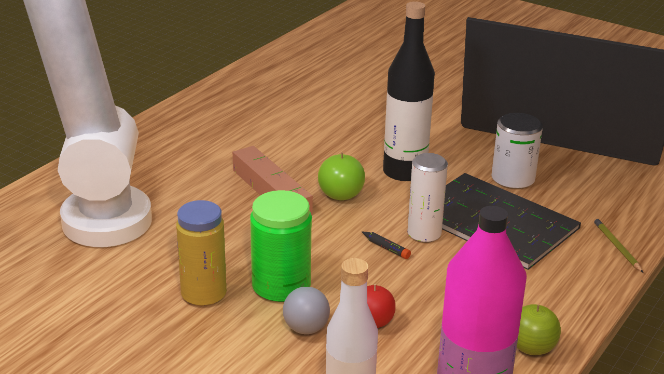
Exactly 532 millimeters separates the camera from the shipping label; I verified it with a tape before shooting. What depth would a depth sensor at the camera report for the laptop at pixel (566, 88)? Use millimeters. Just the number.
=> 1815
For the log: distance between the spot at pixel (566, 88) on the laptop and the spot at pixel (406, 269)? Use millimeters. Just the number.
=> 482
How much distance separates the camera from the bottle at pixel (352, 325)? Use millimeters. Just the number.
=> 1197
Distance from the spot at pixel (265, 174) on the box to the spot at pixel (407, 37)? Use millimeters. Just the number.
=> 319
